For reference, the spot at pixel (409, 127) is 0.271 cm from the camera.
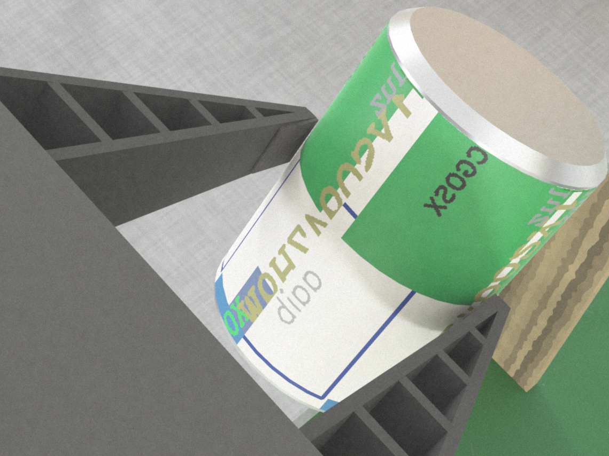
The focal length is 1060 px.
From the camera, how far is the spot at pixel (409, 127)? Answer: That 0.271 cm doesn't fit this picture. I'd estimate 0.271 metres.
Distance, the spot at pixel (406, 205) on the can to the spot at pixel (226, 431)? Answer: 0.113 metres
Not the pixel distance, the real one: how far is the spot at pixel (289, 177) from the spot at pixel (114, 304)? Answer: 0.129 metres
